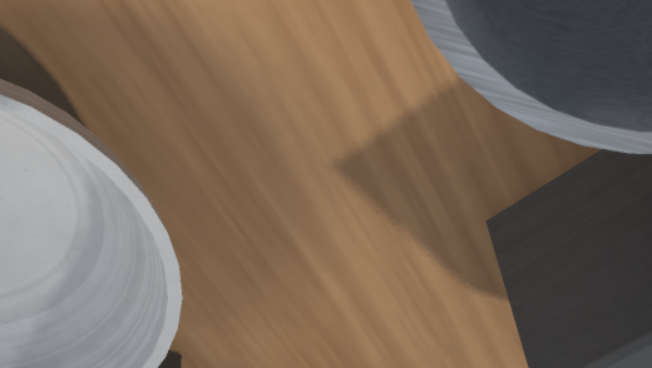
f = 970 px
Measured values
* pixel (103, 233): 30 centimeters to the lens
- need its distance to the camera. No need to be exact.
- It's 30 centimeters away.
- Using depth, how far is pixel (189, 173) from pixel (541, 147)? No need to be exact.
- 11 centimeters
